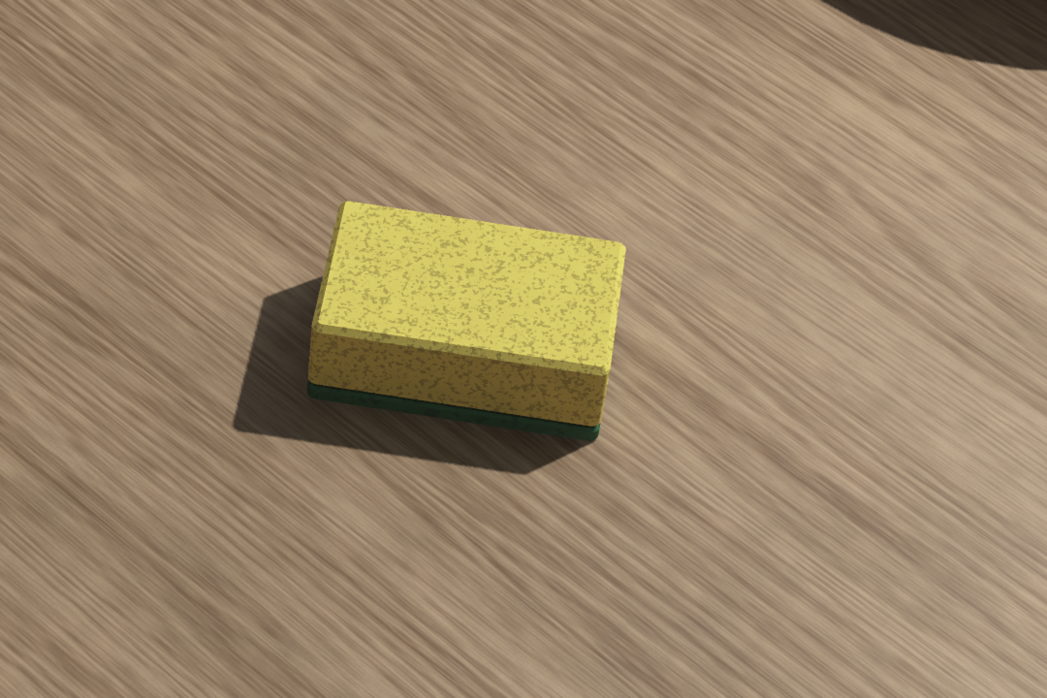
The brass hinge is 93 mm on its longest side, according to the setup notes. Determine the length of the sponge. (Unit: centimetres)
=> 9.5 cm
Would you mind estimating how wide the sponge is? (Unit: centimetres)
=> 6.8 cm
